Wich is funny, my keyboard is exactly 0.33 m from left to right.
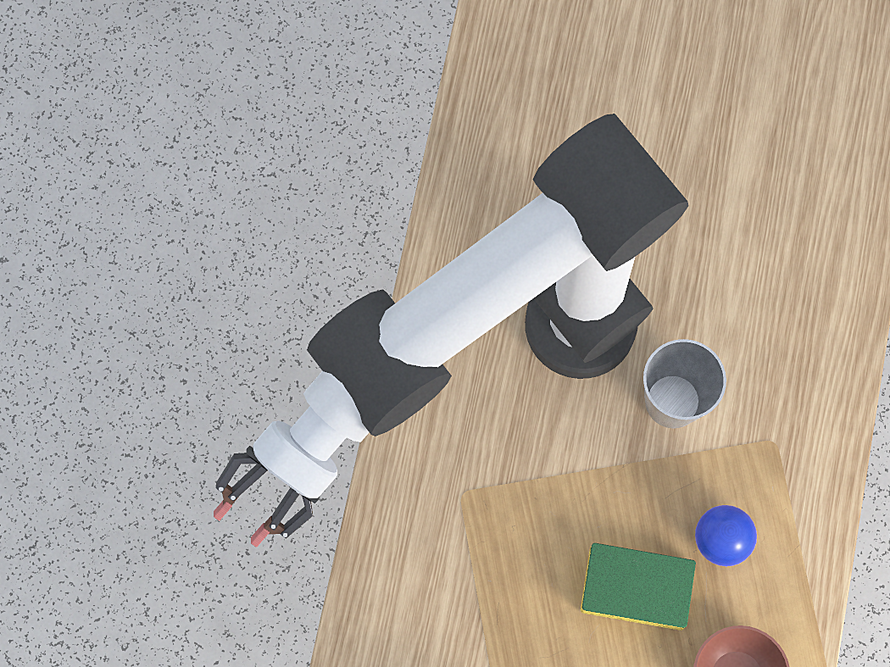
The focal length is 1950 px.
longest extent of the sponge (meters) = 0.11
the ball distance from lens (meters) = 2.11
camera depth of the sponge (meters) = 2.13
